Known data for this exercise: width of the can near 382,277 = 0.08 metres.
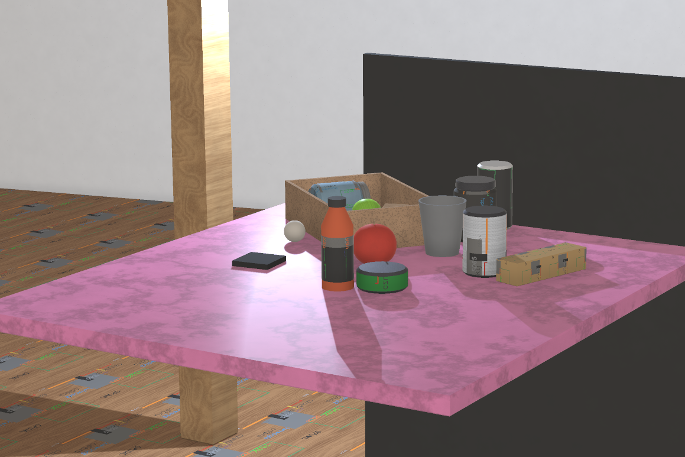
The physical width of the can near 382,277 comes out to 0.08 metres.
